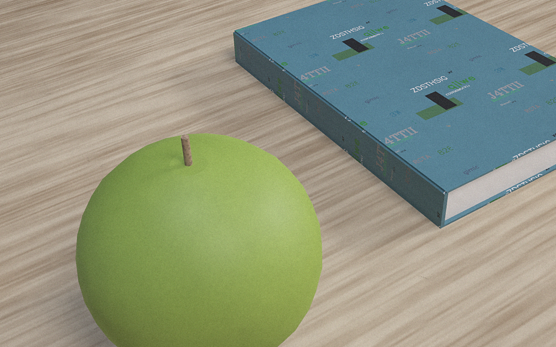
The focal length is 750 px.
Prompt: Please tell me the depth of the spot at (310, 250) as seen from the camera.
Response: 0.235 m

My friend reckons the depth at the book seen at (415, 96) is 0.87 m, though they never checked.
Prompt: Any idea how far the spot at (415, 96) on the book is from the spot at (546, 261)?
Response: 0.102 m

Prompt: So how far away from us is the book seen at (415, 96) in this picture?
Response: 0.357 m

